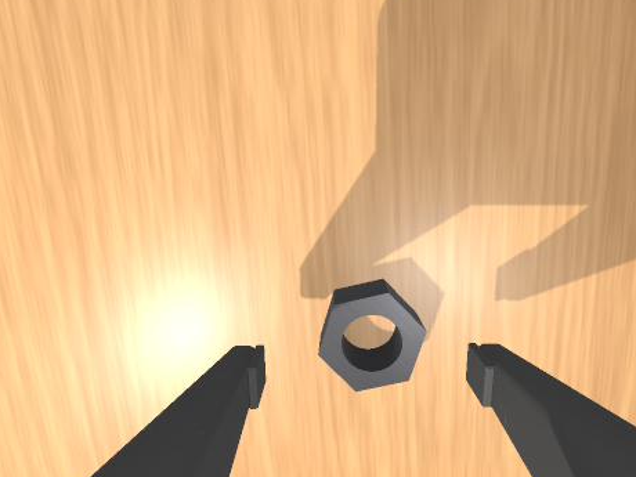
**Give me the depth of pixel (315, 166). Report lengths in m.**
0.137 m

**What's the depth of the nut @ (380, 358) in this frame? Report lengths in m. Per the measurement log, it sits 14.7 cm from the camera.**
0.147 m

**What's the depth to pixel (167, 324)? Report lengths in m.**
0.16 m

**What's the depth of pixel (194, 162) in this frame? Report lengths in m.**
0.148 m

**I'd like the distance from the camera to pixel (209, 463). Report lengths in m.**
0.074 m

